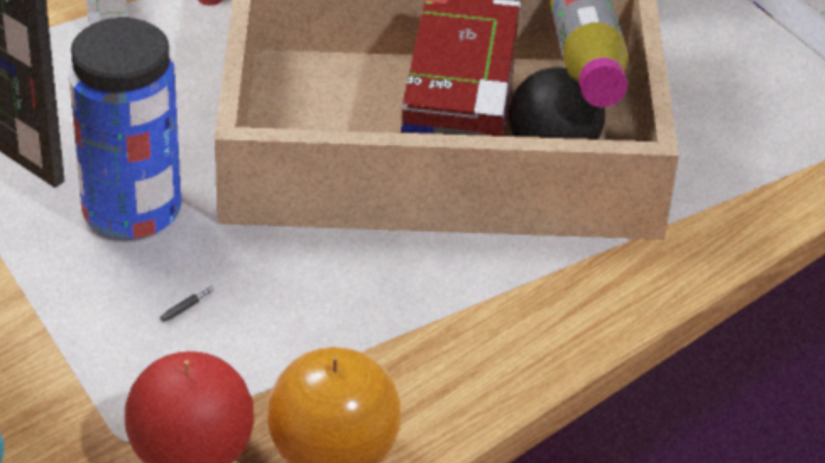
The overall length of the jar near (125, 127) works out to 0.15 m.
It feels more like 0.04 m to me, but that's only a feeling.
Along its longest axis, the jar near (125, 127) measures 0.15 m.
